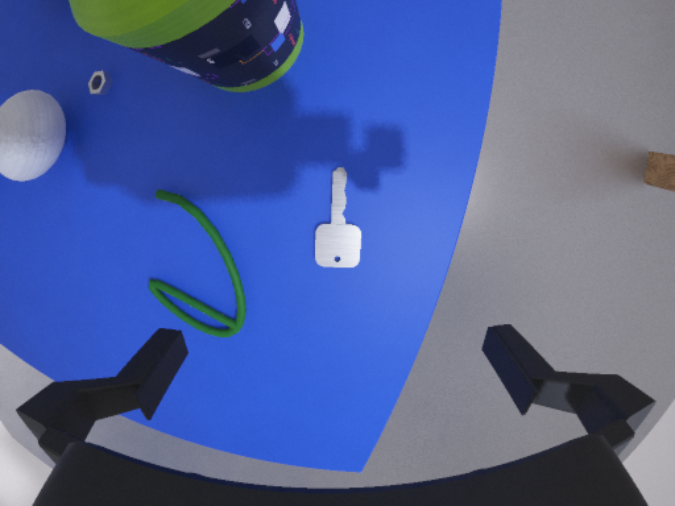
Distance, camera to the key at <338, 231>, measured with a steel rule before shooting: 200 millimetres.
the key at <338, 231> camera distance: 200 millimetres
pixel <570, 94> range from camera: 875 millimetres
